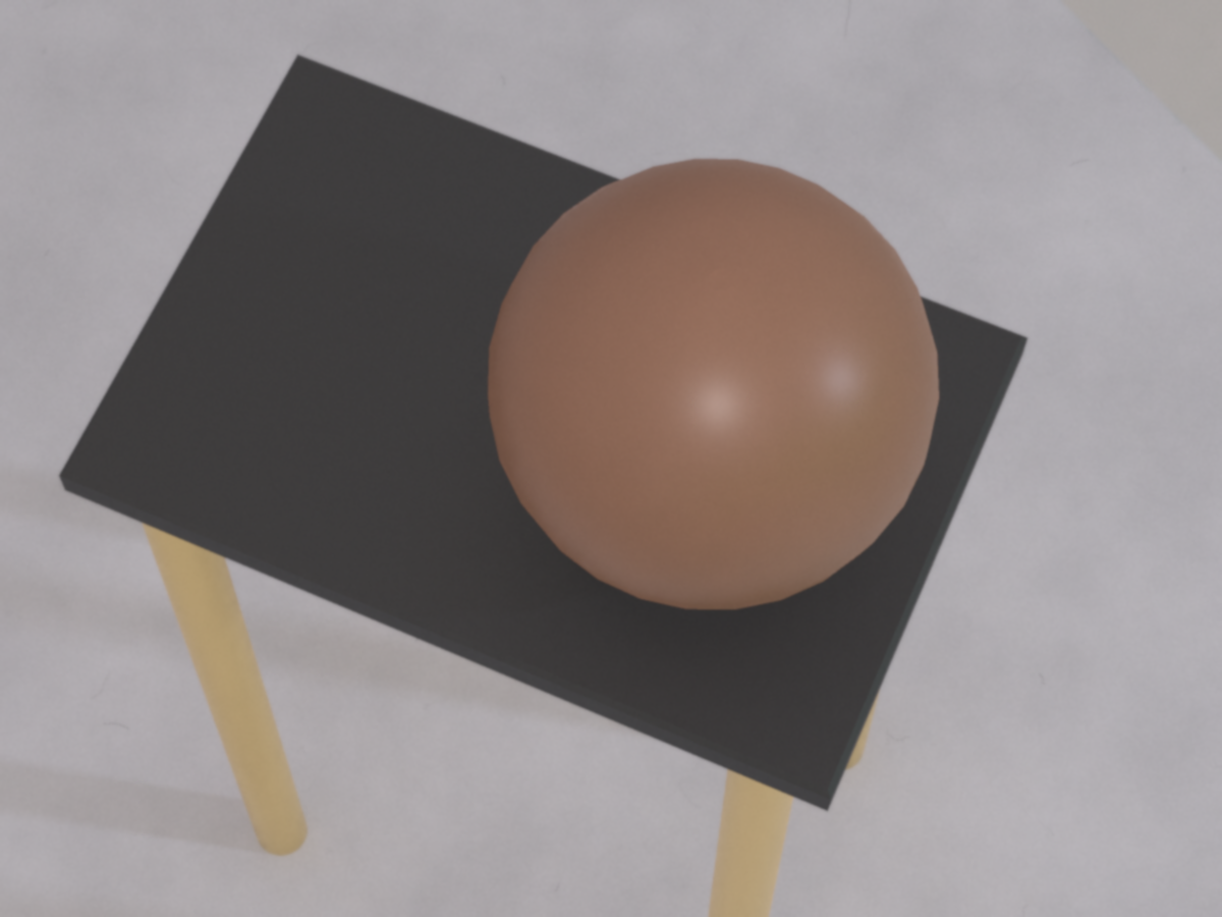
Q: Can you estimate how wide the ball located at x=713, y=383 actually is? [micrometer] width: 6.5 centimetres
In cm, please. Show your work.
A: Physical size ≈ 6.5 cm, as given
So the width is 6.5 cm.
